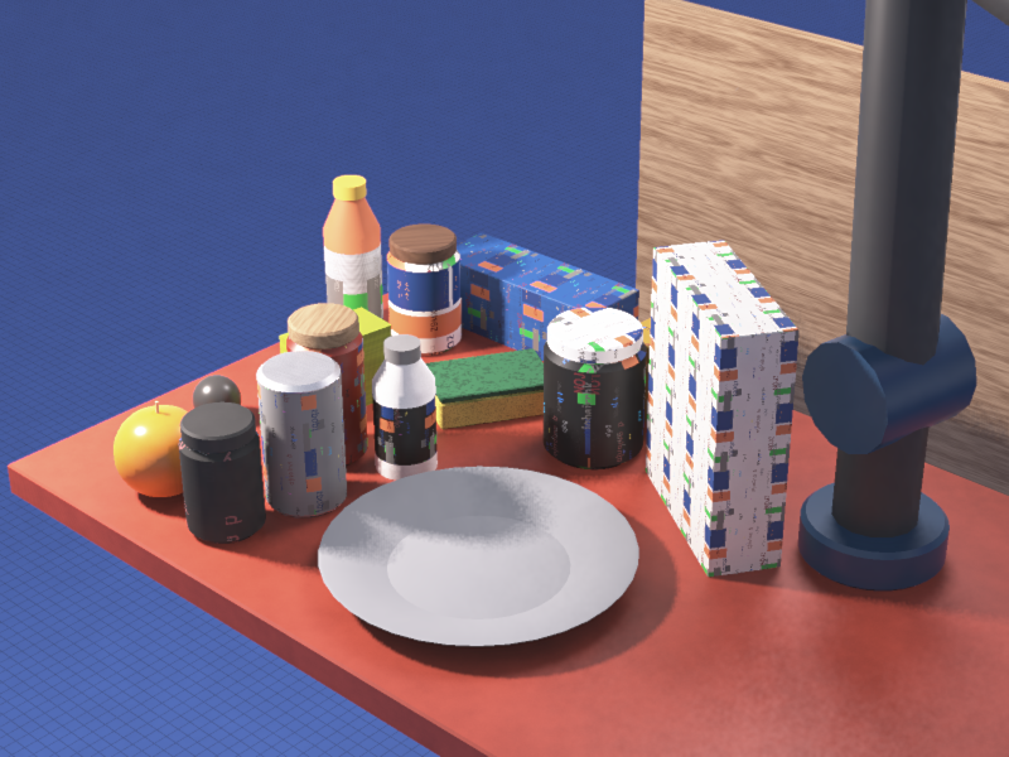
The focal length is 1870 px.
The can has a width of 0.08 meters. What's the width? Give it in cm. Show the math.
Physical size ~ 8.0 cm (your figure)
No estimate is needed, so the answer is 8.0 cm.
